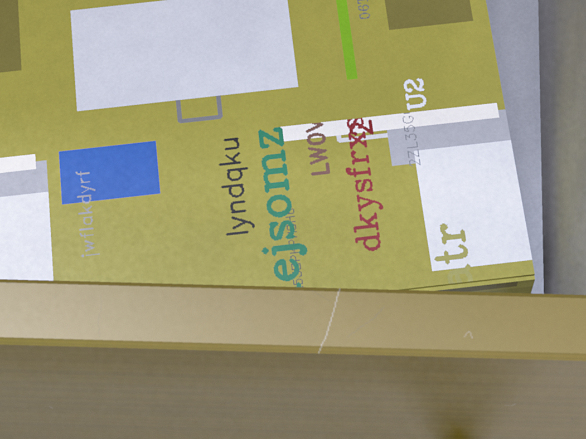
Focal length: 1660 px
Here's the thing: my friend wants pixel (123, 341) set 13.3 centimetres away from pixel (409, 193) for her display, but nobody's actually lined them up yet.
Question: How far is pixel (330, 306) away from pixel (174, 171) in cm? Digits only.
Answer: 14.1

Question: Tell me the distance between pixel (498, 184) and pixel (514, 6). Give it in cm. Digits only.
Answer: 6.5

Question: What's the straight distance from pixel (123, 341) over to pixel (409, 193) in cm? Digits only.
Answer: 14.5

